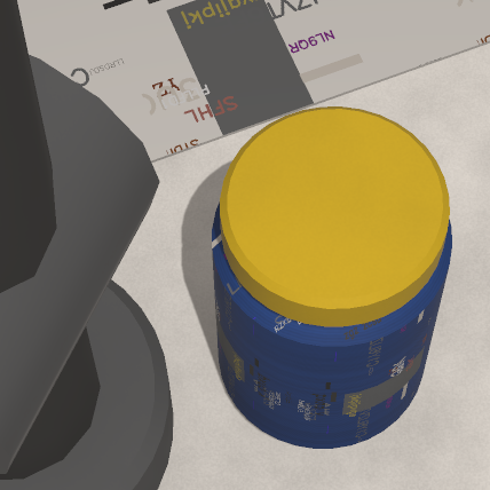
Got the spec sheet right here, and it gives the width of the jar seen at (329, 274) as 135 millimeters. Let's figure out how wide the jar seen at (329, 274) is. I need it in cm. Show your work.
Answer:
Real size = 13.5 cm (as stated)
There's nothing to calculate: the width is 13.5 cm.
